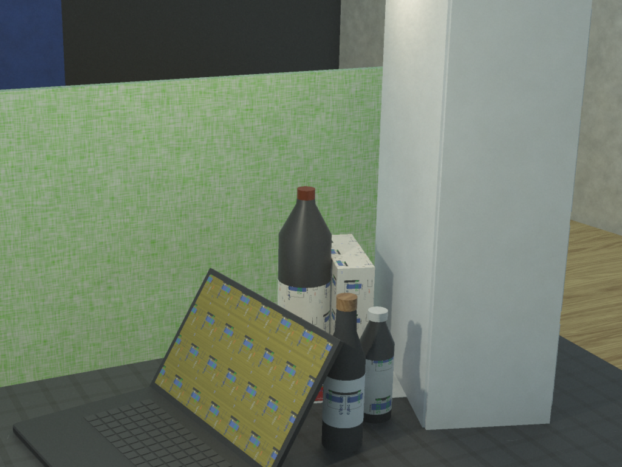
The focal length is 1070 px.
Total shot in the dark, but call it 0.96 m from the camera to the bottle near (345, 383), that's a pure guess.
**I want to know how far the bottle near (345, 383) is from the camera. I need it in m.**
1.52

